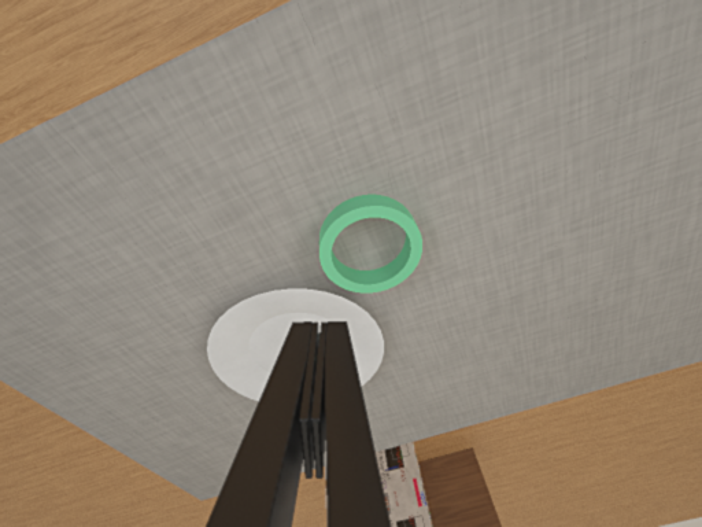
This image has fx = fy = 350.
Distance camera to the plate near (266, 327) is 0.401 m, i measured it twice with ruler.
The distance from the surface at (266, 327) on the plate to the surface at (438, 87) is 0.297 m.
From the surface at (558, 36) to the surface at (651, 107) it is 0.114 m.
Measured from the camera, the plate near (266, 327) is 0.401 m away.
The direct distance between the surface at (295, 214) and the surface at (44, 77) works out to 0.922 m.
